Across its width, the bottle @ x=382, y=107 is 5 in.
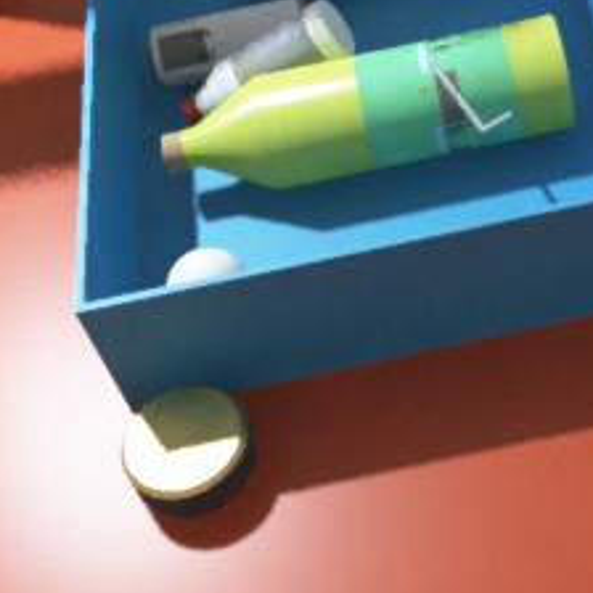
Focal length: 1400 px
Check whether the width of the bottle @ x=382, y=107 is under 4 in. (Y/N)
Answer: N
